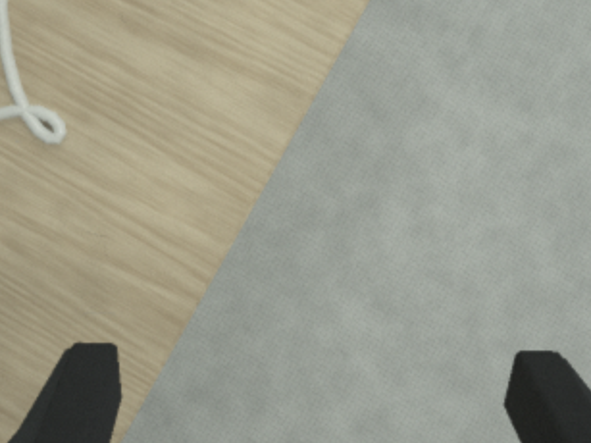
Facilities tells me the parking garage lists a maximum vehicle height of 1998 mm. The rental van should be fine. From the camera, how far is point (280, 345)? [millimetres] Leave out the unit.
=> 1165
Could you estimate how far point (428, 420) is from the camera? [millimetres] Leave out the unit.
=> 1193
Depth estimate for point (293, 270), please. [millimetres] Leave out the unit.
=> 1161
